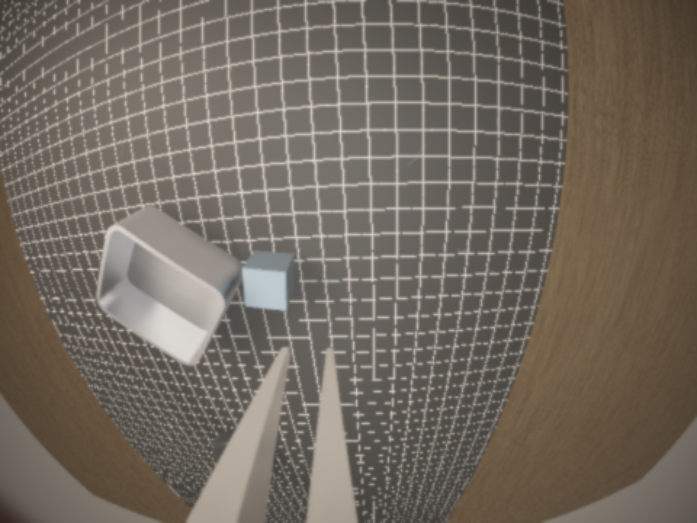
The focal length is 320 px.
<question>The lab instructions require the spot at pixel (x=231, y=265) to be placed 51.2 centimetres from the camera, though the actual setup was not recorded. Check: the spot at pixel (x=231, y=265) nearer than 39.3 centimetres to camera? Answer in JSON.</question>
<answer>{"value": true}</answer>
